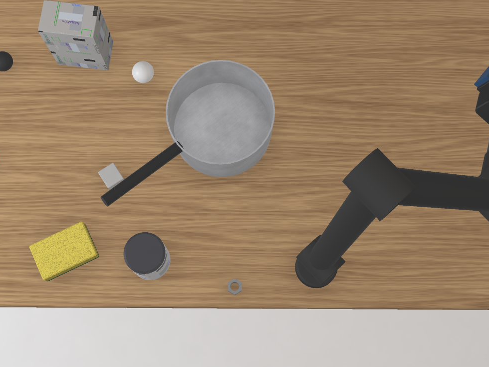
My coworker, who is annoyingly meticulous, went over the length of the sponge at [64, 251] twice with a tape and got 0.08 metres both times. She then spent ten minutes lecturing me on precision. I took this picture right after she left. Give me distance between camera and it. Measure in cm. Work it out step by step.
Physical size ≈ 8.0 cm (as stated)
Edge pixels: (36, 264), (91, 238)
Size in pixels = √((91 - 36)² + (264 - 238)²) = 61 px
Focal length ≈ 850 px
Distance = focal length × physical size / size in pixels = 850 × 8.0 / 61 = 111.5 cm
